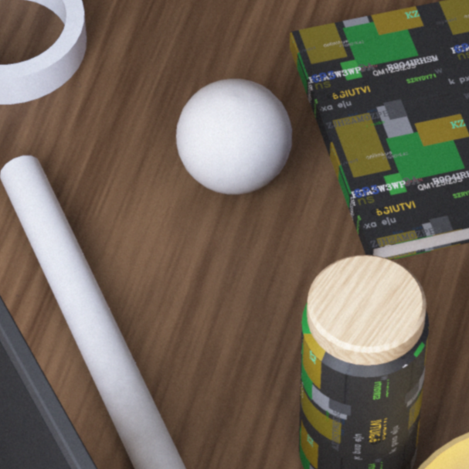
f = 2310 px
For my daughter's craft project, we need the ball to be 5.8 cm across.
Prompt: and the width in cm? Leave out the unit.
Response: 6.6

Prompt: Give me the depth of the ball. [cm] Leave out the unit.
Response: 130.8

